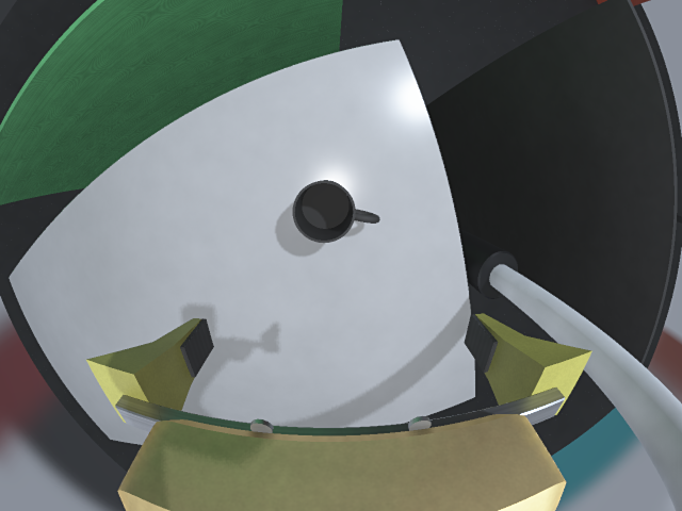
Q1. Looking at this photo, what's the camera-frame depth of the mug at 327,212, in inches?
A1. 15.1 inches

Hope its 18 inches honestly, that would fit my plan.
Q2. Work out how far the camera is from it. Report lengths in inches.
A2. 15.1 inches

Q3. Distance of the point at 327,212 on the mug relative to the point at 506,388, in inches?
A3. 13.4 inches

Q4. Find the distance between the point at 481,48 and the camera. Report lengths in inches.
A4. 39.1 inches

